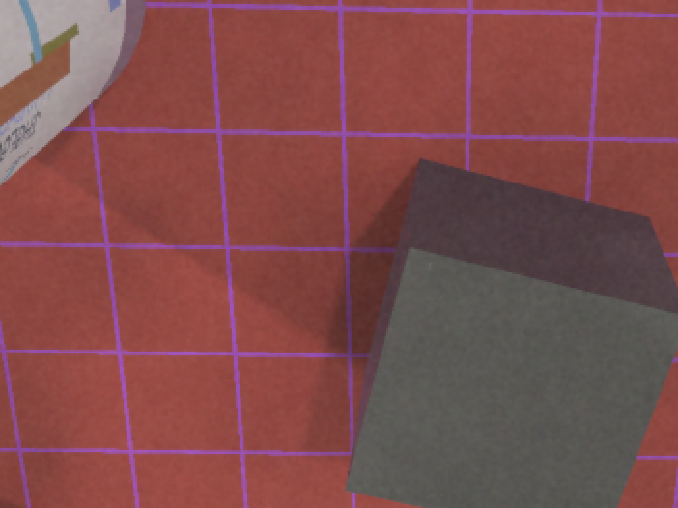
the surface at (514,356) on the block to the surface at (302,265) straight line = 6 centimeters
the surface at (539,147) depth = 23 centimeters
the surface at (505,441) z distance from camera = 20 centimeters
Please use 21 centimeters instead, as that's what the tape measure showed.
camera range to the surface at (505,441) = 21 centimeters
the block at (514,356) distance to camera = 20 centimeters
